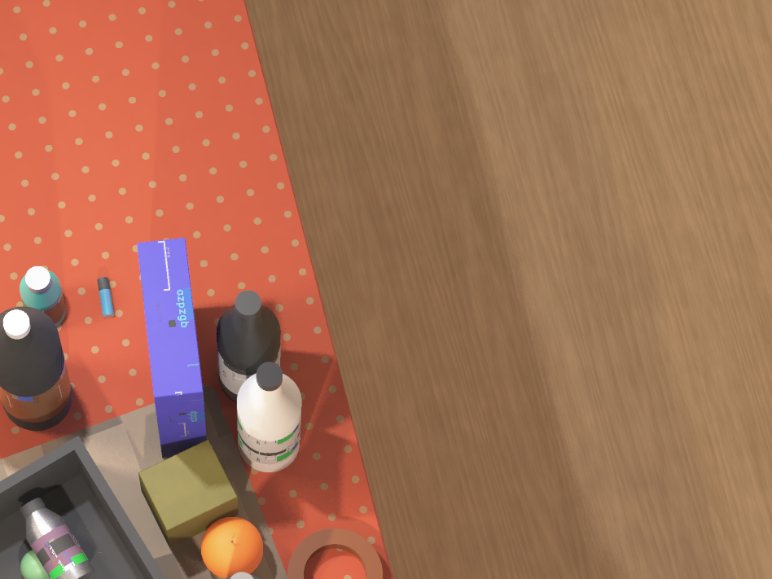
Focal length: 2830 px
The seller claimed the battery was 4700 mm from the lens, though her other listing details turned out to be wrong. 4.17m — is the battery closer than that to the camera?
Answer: Yes.
